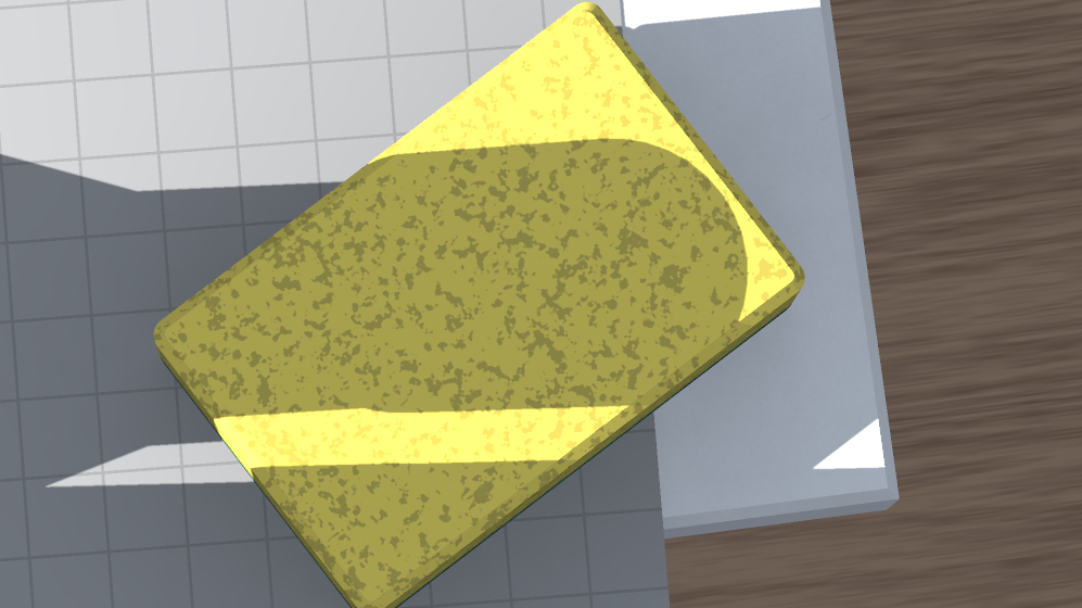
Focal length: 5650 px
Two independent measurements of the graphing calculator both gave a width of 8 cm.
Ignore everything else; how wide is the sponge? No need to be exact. 6 cm.
